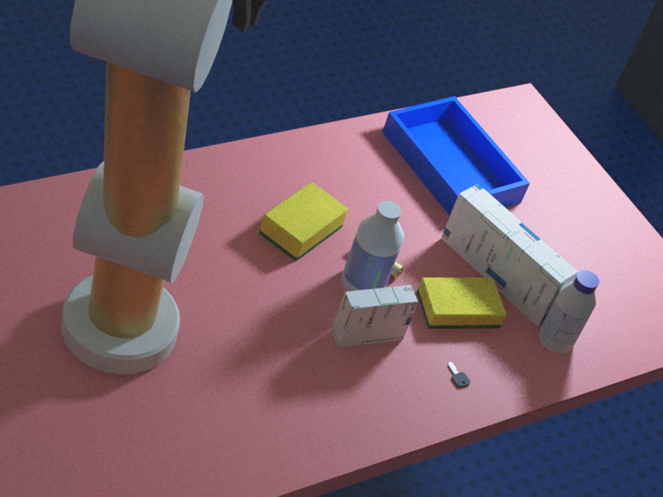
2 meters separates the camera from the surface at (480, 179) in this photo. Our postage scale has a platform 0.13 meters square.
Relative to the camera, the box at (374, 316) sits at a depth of 1.7 meters.
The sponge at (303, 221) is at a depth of 1.8 meters.
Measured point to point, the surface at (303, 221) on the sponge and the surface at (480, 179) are 0.3 meters apart.
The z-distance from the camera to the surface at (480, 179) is 2 meters.
